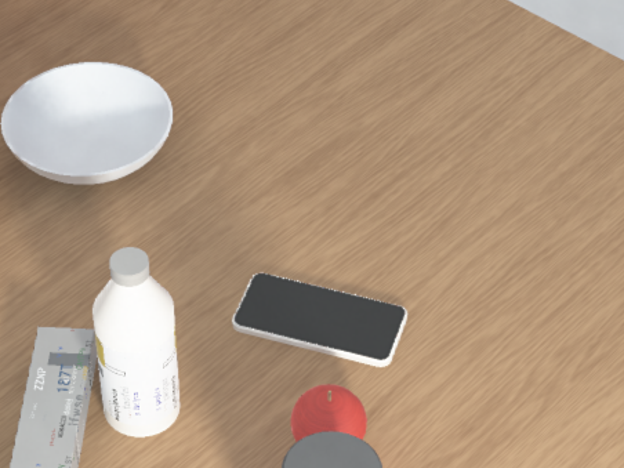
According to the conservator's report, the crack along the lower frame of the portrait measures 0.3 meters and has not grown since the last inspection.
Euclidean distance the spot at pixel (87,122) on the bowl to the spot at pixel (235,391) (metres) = 0.37
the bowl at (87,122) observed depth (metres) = 1.7
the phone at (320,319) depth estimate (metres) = 1.51
